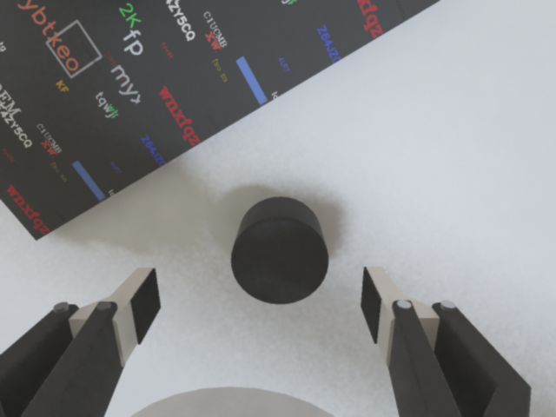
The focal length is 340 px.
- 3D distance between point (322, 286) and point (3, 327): 19.2 centimeters
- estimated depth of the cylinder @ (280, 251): 15.1 centimeters
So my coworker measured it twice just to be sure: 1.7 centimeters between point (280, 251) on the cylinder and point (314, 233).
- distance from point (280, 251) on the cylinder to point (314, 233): 1.7 centimeters
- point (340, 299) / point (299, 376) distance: 6 centimeters
